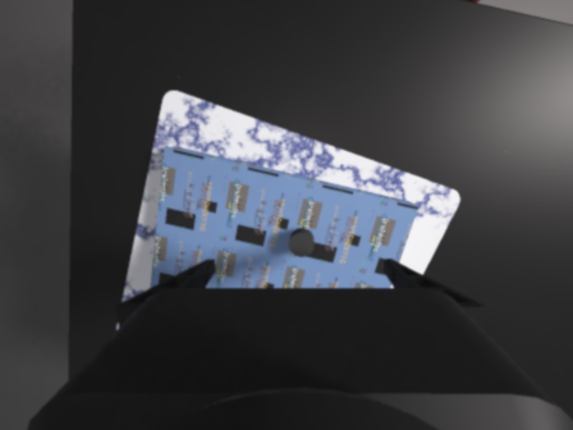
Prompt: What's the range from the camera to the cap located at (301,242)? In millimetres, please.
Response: 190 mm.

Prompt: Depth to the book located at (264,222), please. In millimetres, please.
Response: 203 mm.

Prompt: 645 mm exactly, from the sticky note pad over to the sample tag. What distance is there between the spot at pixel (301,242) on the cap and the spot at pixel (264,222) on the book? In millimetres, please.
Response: 36 mm.

